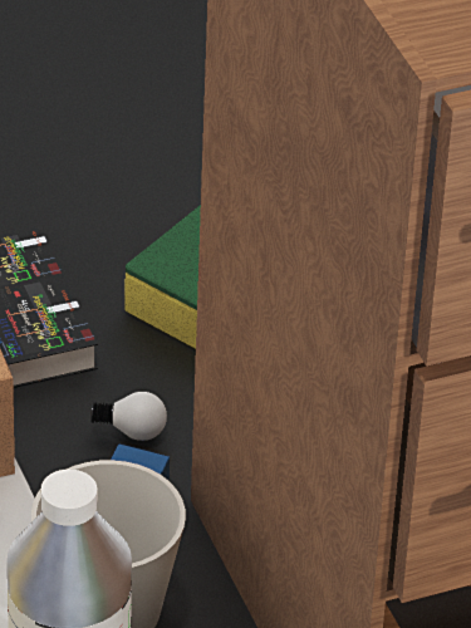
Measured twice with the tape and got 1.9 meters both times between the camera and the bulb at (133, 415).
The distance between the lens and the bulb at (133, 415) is 1.9 meters.
